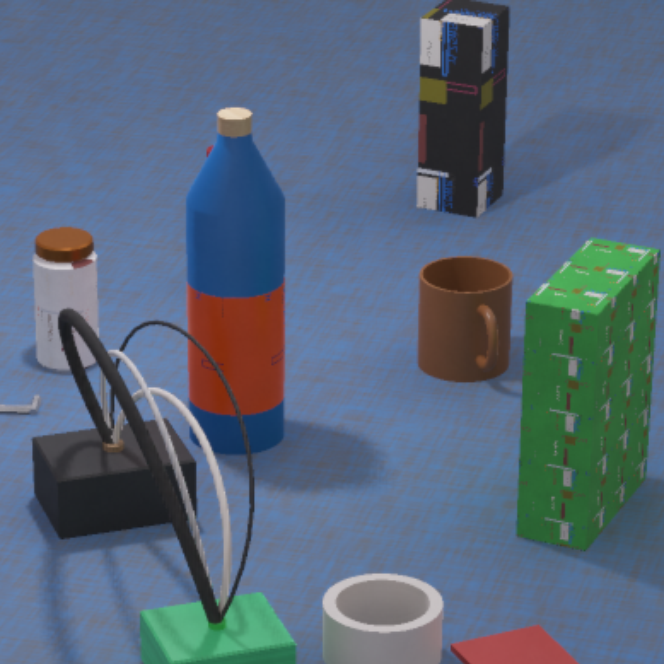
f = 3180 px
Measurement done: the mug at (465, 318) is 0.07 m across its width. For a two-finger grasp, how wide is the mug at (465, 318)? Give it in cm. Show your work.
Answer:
Actual span ≈ 7.0 cm (as stated)
No estimate is needed, so the answer is 7.0 cm.
